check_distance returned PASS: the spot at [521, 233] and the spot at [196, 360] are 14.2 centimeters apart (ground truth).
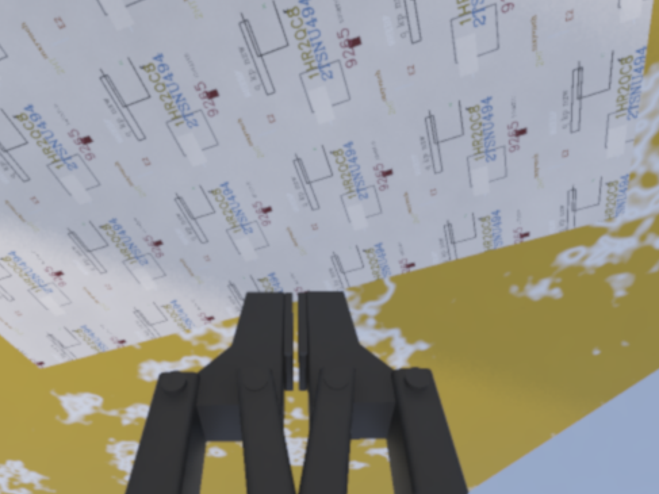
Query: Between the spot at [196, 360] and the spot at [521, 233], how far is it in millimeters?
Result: 142 mm
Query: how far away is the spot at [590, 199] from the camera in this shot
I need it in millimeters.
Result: 159 mm
